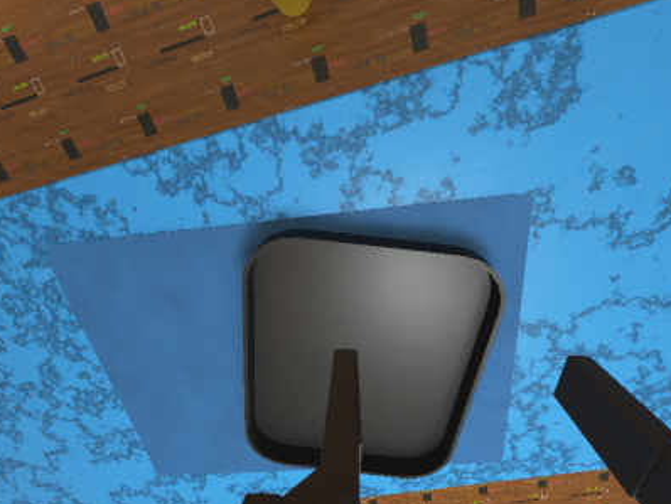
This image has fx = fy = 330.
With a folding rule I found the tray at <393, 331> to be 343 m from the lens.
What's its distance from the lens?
That 343 m doesn't fit this picture. I'd estimate 343 millimeters.

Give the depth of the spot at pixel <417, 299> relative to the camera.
About 328 millimeters

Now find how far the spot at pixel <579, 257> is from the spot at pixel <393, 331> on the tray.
About 188 millimeters

